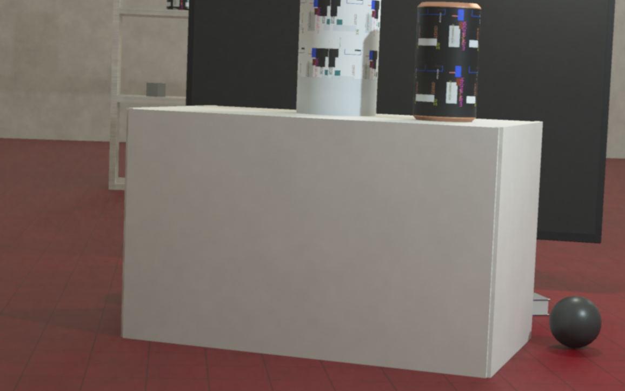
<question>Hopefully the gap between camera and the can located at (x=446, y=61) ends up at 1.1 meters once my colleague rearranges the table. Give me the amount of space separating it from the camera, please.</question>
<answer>~1.4 meters</answer>
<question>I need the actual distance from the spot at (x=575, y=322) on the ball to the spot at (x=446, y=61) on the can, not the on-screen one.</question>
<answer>~0.3 meters</answer>
